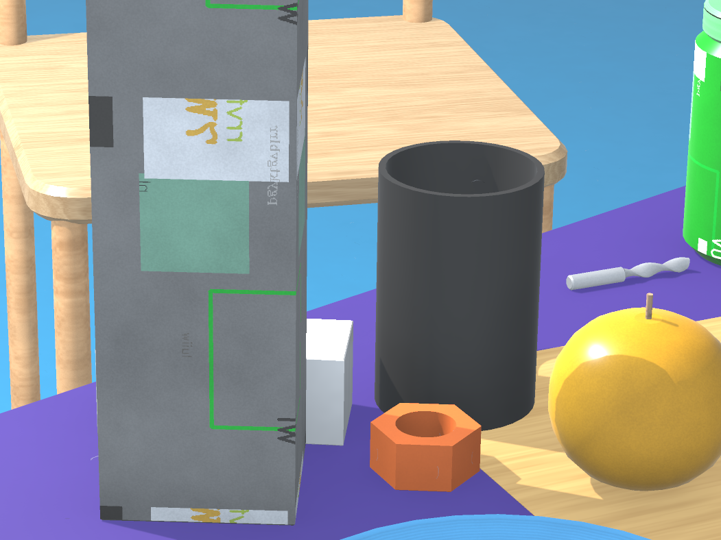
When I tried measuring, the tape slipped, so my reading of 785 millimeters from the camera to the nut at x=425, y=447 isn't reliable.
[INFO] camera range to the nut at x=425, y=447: 1004 millimeters.
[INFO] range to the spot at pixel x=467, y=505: 1001 millimeters.
